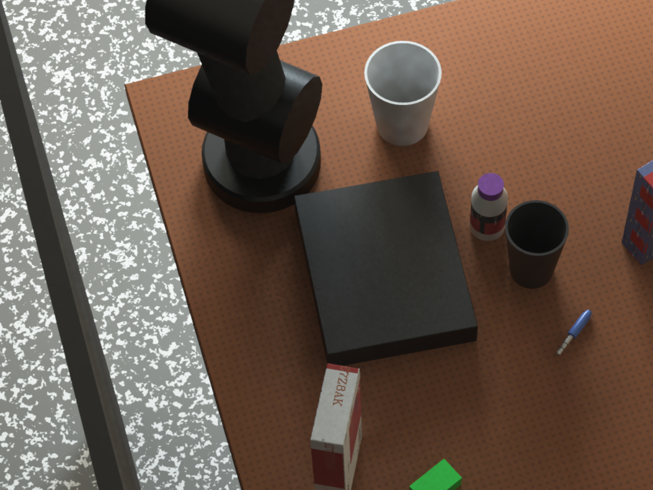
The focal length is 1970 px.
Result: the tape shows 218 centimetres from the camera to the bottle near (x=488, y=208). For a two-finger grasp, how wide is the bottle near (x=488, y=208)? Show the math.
Distance = 218.0 cm (from the question)
Opposite edges: (470, 205), (506, 208)
Size in pixels = √((506 − 470)² + (208 − 205)²) = 36 px
True size = distance × size in pixels / focal length = 218.0 × 36 / 1970 = 4.0 cm
